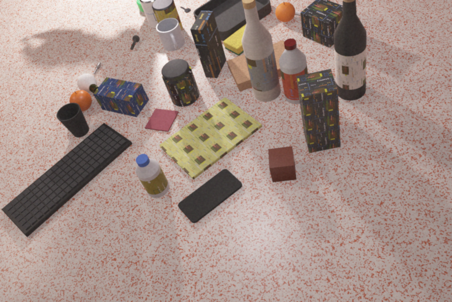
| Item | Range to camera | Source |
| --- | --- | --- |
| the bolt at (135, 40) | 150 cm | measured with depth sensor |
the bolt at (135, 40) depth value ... 150 cm.
